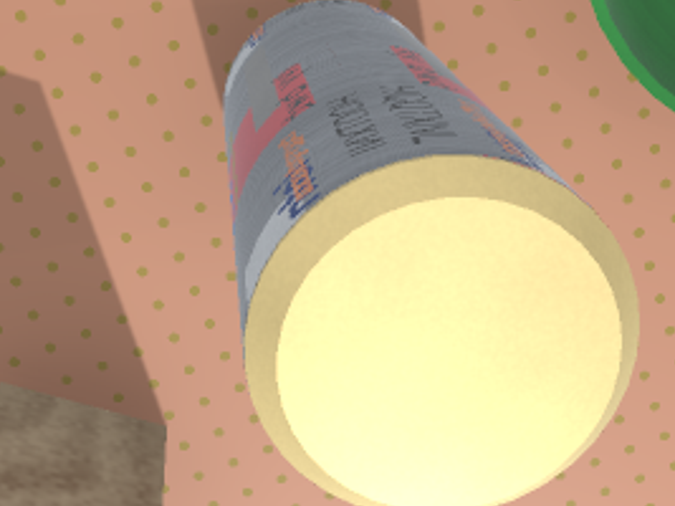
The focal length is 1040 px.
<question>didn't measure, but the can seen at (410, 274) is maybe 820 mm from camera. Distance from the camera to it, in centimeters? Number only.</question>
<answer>13.3</answer>
